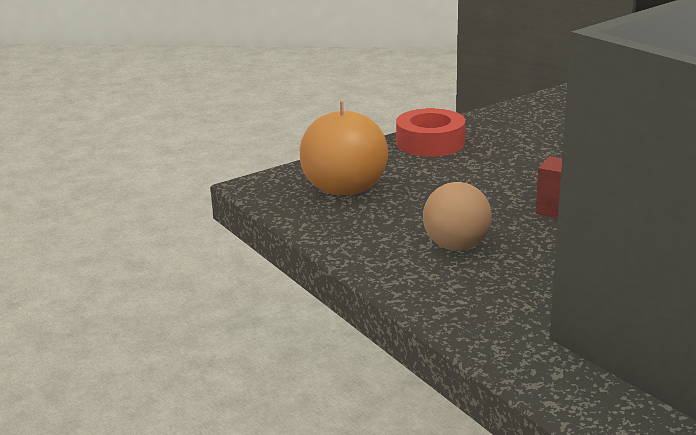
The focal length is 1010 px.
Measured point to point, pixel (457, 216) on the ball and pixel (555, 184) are 0.09 metres apart.
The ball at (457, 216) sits 0.614 metres from the camera.
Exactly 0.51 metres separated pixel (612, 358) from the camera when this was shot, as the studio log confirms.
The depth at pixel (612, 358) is 0.51 metres.
